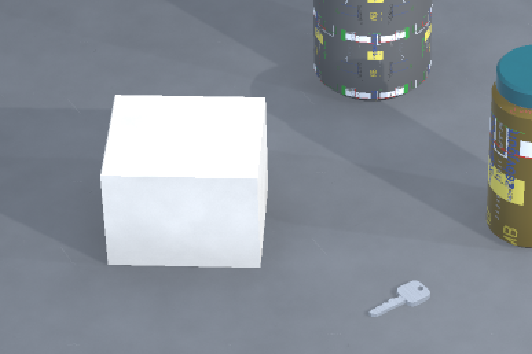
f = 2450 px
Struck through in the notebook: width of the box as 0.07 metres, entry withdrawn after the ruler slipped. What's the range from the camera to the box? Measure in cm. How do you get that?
True size ≈ 11.6 cm
Opposite edges: (100, 179), (267, 182)
Size in the image = sqrt((267 - 100)^2 + (182 - 179)^2) = 167 px
Distance = focal length * true size / size in the image = 2450 * 11.6 / 167 = 170.2 cm
